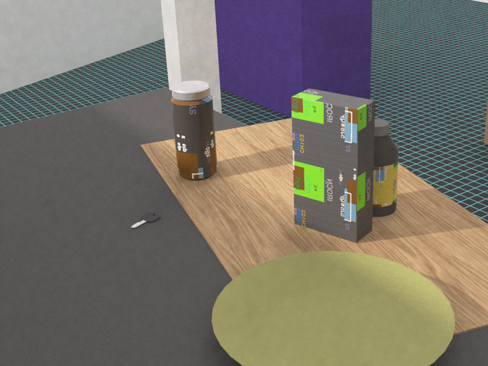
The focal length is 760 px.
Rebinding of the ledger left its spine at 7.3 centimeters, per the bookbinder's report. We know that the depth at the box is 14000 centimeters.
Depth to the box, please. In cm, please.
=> That 14000 centimeters doesn't fit this picture. I'd estimate 93.2 centimeters.
